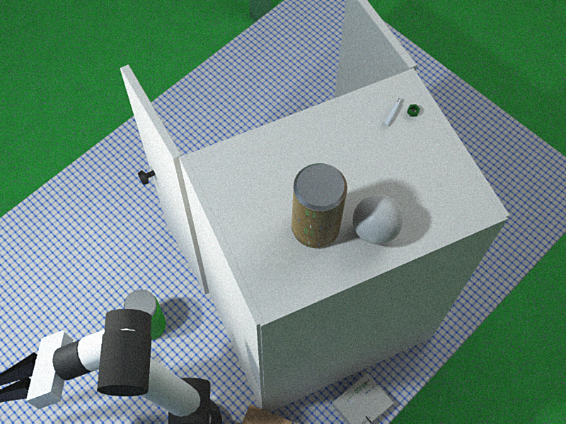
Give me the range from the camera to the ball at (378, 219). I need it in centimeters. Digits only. 97.1
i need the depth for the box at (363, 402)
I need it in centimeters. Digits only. 146
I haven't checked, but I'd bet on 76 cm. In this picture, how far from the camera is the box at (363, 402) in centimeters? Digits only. 146
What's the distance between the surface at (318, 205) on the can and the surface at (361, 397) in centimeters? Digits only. 67.1
